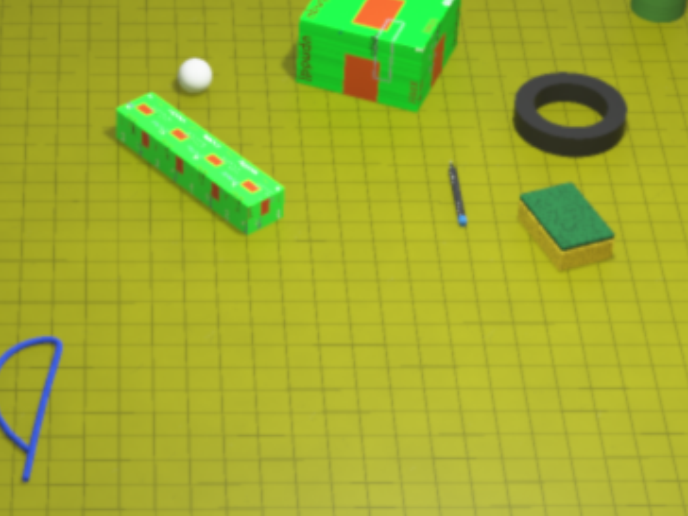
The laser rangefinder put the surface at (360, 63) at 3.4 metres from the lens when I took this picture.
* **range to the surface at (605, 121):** 3.4 metres
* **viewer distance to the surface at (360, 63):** 3.4 metres
